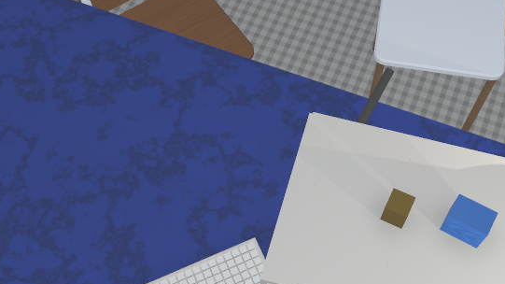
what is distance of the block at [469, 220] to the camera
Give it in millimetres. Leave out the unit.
922
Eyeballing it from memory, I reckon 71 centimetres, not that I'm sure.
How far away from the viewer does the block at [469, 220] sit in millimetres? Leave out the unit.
922
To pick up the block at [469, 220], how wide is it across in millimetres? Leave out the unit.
63
